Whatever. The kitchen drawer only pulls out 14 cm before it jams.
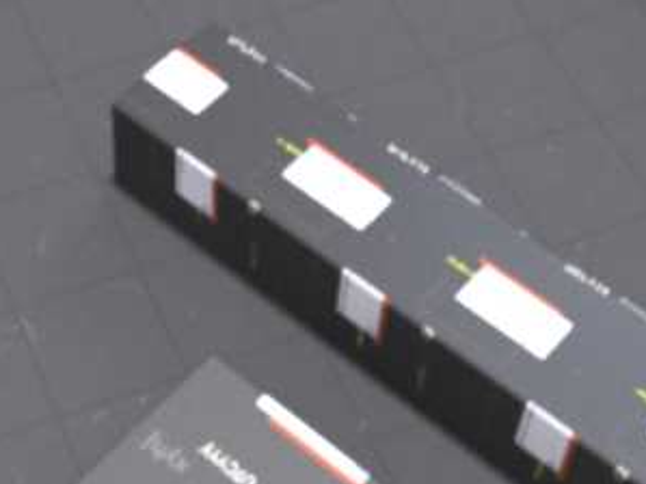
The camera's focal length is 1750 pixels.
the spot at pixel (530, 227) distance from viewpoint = 57.2 cm
